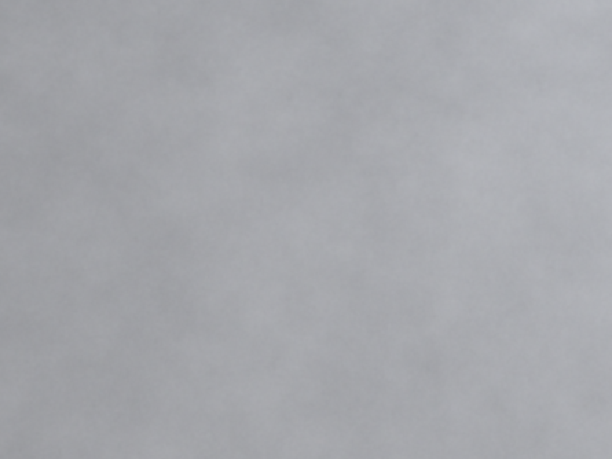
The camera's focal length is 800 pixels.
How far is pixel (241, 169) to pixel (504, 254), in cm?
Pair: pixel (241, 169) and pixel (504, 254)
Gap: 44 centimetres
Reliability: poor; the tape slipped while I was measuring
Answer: 13.7
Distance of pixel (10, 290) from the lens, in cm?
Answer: 38.5
